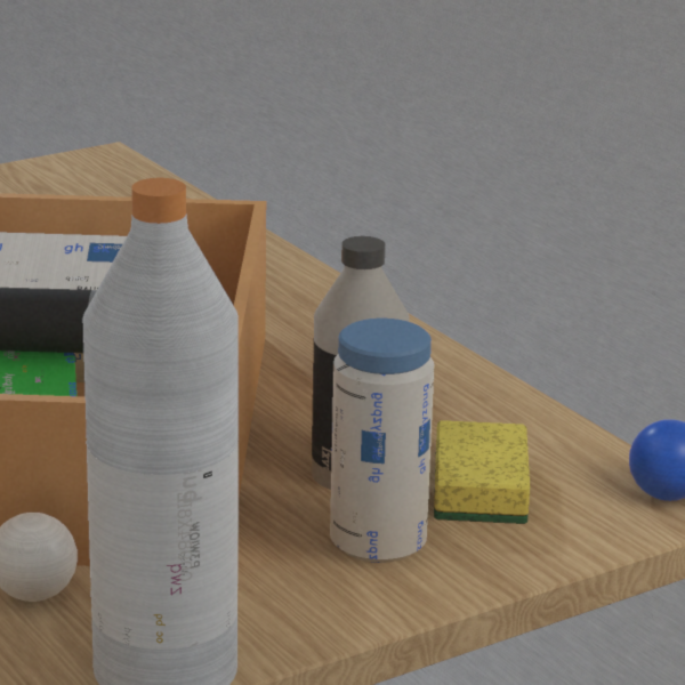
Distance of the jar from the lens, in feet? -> 4.5 feet
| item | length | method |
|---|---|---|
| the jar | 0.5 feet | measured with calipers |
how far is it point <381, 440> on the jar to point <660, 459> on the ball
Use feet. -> 0.7 feet
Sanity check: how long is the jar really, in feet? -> 0.5 feet
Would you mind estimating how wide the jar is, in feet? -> 0.2 feet
